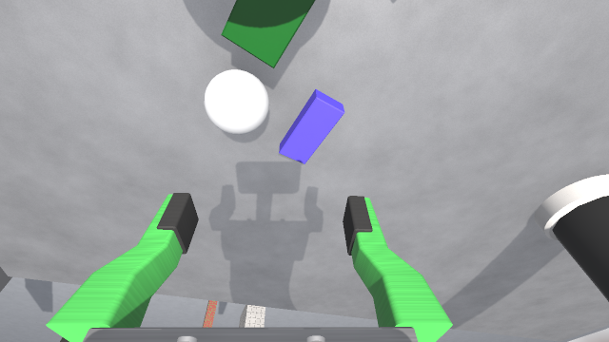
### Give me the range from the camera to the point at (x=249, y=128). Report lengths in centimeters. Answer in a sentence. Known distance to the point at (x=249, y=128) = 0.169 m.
It's 16.9 cm away.

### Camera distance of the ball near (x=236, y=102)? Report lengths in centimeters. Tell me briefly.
Depth: 15.5 cm.

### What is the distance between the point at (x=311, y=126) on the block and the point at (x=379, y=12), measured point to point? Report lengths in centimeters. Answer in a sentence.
I get 8.1 cm.

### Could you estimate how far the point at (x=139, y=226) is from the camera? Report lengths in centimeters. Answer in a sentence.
The camera is 29.1 cm from the point at (x=139, y=226).

